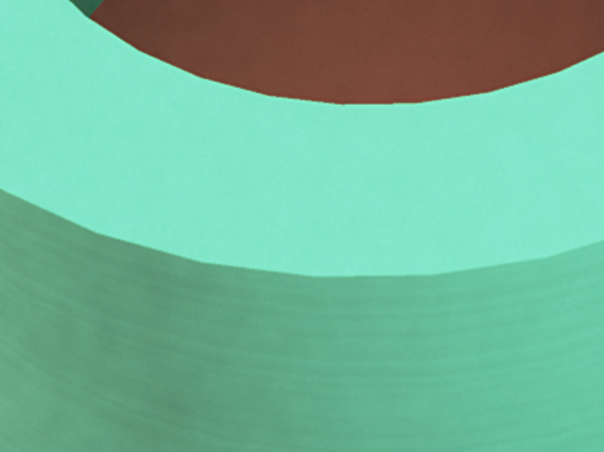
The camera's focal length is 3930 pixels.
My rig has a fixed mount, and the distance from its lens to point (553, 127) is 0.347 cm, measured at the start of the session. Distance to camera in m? About 0.347 m, going by the photo. Is 0.347 cm a typo?
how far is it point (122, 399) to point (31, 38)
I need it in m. Approximately 0.034 m.
